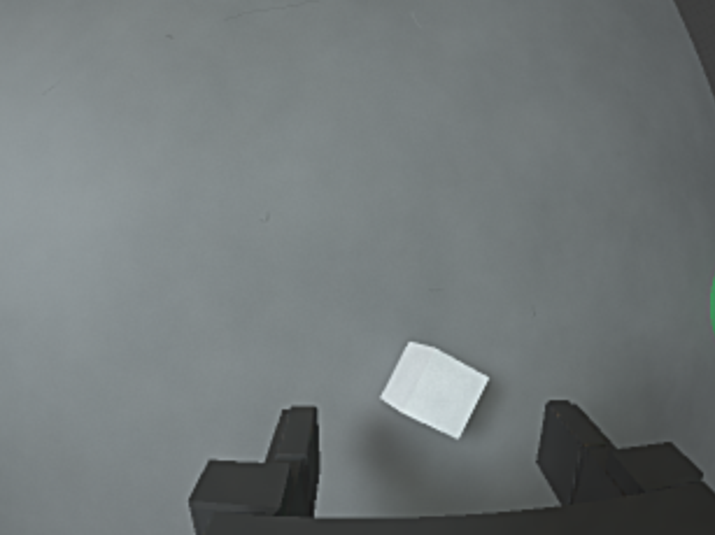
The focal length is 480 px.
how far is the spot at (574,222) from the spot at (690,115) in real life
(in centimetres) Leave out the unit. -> 13.9
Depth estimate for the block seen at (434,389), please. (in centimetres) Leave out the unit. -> 16.5
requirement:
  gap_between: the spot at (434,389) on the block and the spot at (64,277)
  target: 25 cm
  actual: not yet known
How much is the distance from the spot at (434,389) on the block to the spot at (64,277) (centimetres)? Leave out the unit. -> 14.4
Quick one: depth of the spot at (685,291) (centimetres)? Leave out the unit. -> 23.7
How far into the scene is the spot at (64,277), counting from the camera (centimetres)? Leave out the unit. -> 15.8
